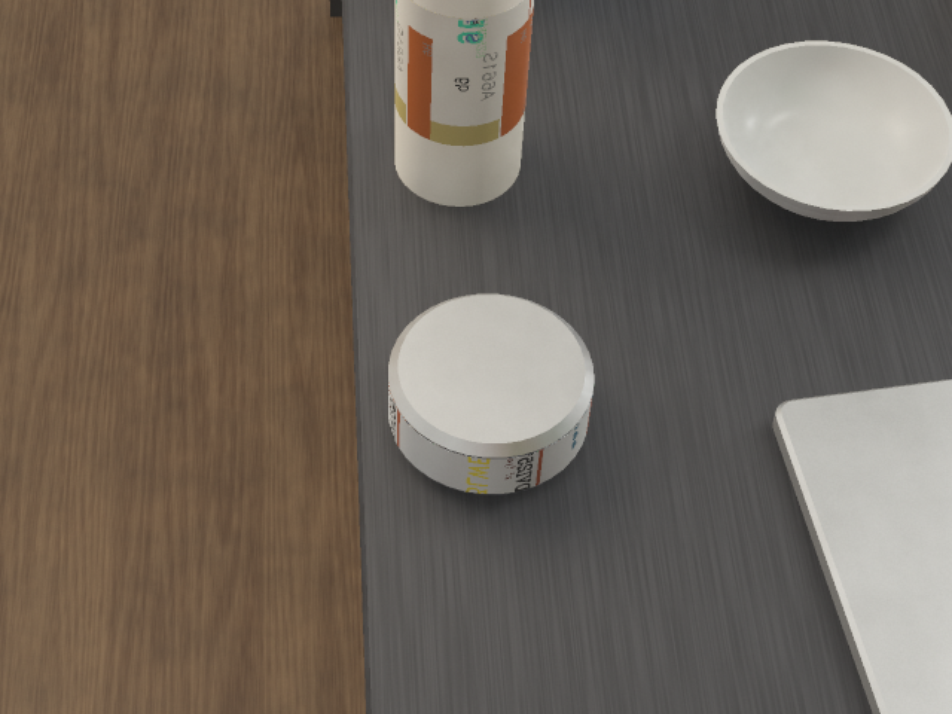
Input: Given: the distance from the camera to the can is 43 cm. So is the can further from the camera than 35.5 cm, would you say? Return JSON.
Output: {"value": true}
